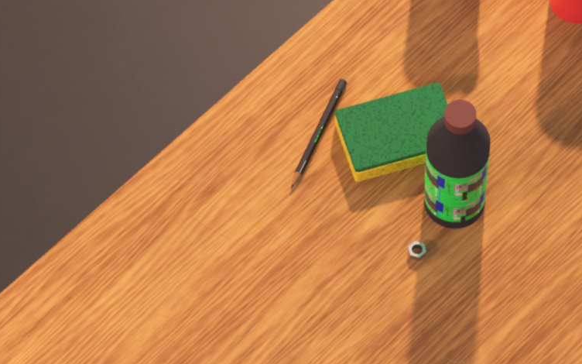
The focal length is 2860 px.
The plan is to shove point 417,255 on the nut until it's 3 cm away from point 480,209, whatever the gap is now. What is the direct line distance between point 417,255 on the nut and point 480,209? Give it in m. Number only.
0.08
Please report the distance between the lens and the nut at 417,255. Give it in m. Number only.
2.79
